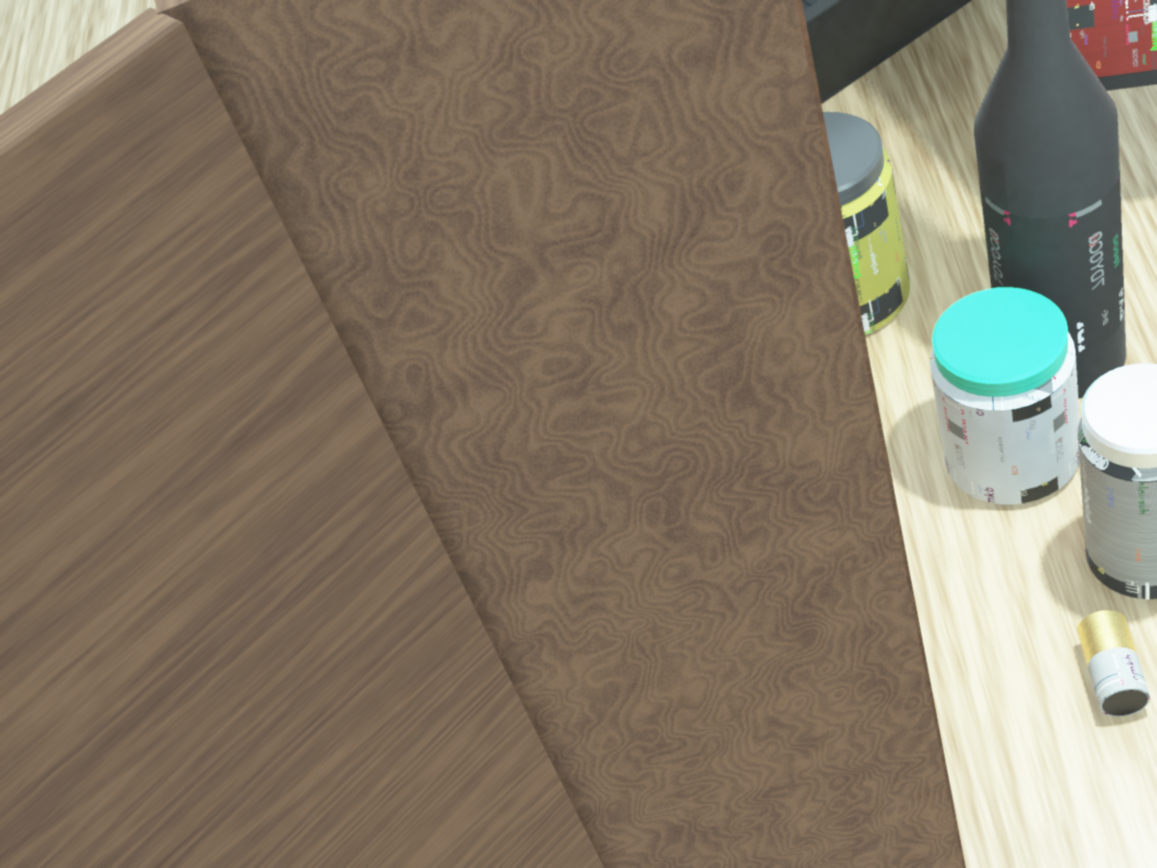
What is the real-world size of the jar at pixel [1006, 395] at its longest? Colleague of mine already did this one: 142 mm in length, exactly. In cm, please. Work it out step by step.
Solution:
Physical span = 14.2 cm (from the question)
Answer: 14.2 cm
